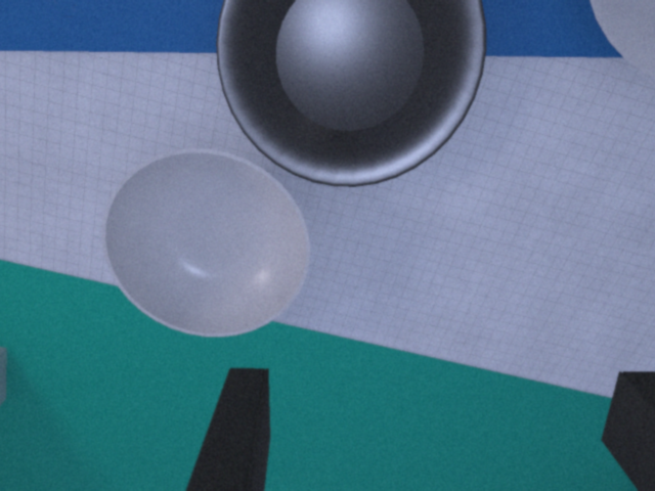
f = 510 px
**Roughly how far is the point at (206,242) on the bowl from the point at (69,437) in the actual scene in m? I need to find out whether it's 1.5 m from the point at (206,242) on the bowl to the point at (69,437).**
~1.403 m

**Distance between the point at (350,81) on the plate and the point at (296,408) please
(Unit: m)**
~1.257 m

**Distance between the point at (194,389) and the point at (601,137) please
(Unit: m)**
~1.294 m

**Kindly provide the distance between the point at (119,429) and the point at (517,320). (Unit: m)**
~1.387 m

